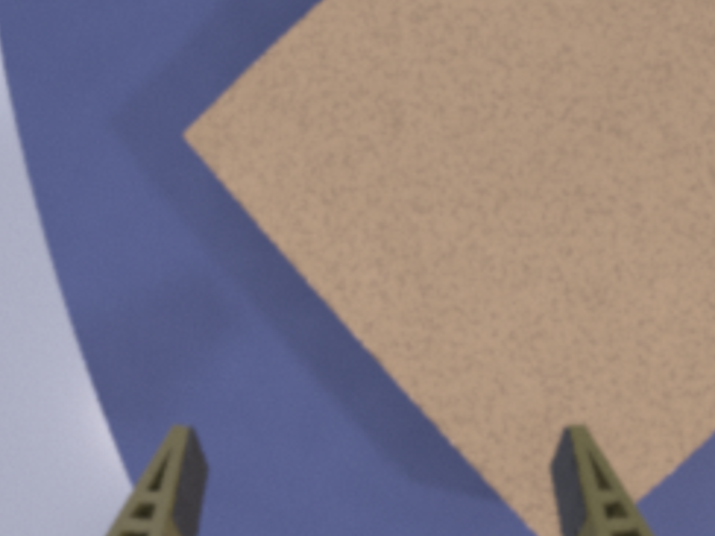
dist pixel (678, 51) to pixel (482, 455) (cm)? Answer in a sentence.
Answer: It's about 13.2 cm.
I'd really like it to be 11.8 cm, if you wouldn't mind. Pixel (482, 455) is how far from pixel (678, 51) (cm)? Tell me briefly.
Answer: Just about 13.2 cm.
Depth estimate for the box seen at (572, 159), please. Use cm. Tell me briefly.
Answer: Estimated at 18.2 cm.
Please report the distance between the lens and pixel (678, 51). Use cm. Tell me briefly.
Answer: Roughly 17.6 cm.
